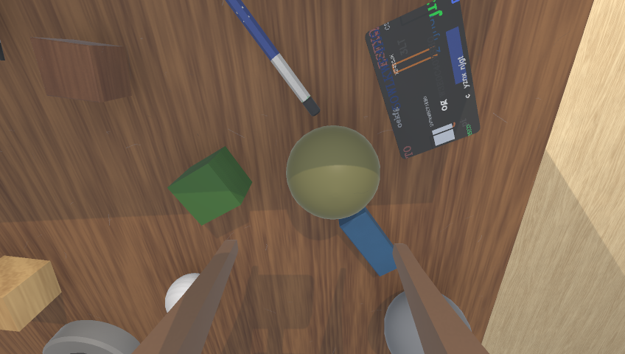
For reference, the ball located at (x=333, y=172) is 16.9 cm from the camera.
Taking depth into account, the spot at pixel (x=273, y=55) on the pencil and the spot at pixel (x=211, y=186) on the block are 11.1 cm apart.
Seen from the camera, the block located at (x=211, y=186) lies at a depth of 20.6 cm.
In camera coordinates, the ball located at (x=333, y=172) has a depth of 16.9 cm.
